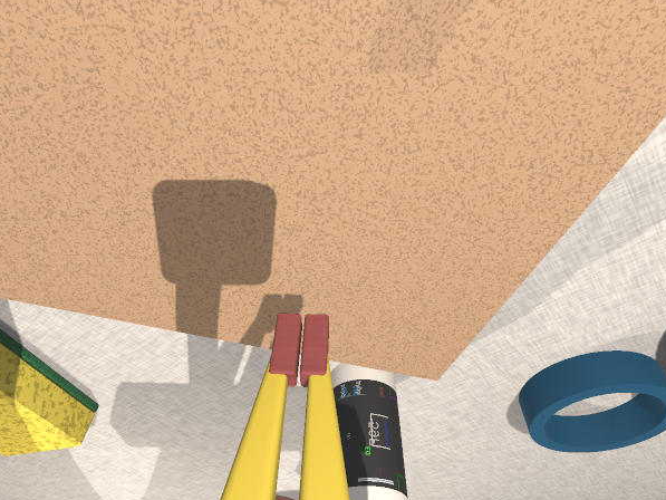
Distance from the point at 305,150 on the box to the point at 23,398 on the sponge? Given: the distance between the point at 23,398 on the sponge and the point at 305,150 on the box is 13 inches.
13 inches
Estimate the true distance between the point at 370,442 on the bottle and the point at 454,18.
10.4 inches
